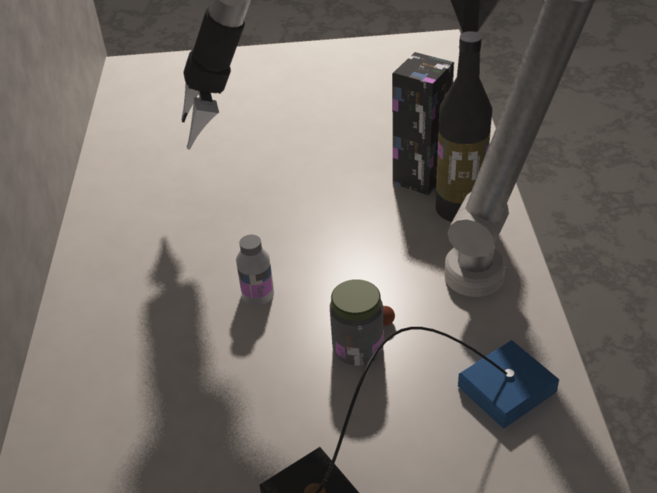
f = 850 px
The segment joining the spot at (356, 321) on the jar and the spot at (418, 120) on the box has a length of 38 cm.
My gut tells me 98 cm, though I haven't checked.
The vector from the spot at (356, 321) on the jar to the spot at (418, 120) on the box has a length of 38 cm.
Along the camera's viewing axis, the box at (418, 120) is 130 cm out.
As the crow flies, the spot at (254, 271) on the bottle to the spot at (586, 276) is 130 cm.
